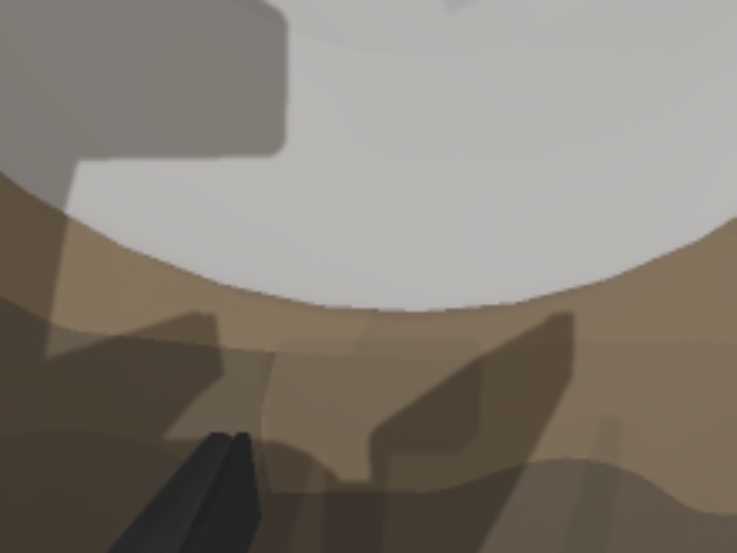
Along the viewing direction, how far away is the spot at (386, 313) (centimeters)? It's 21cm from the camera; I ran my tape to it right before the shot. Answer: 21cm.
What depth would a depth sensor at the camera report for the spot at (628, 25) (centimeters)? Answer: 17.1cm.
